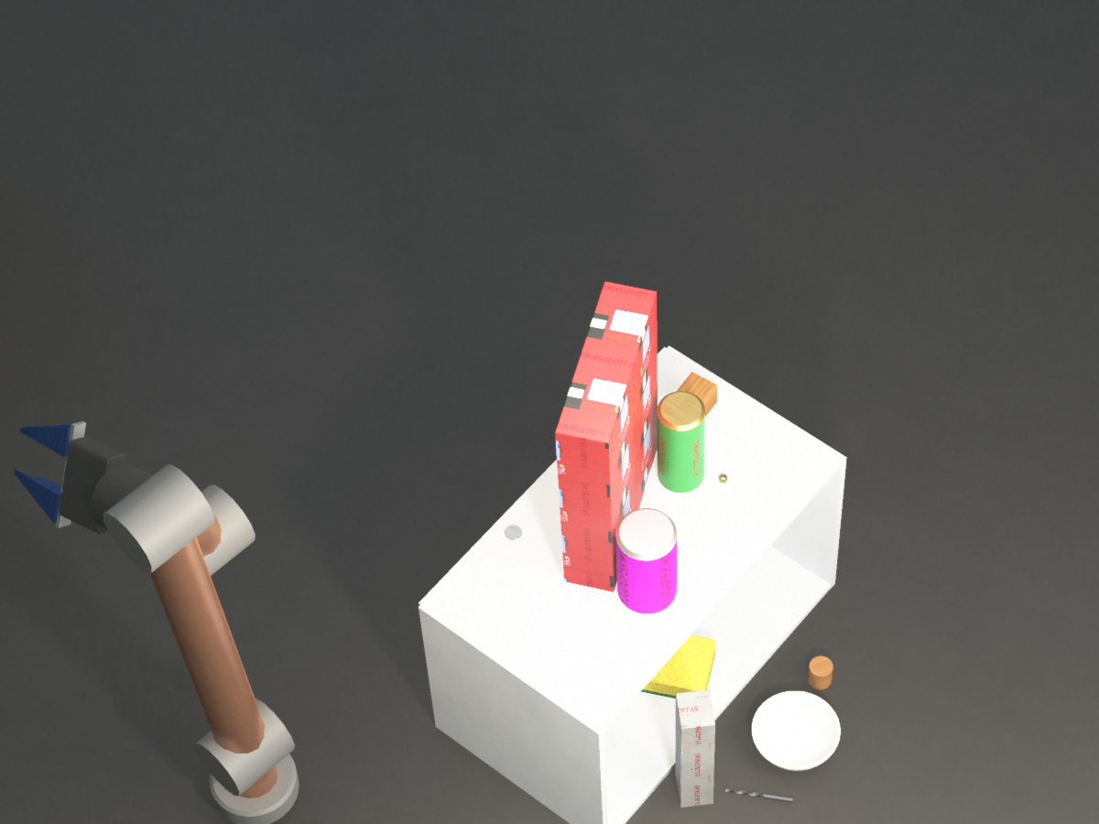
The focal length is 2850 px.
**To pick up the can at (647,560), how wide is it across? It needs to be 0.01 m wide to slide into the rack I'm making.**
0.06 m

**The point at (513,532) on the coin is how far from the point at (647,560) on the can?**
0.22 m

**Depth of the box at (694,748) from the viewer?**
3.18 m

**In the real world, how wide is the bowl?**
0.1 m

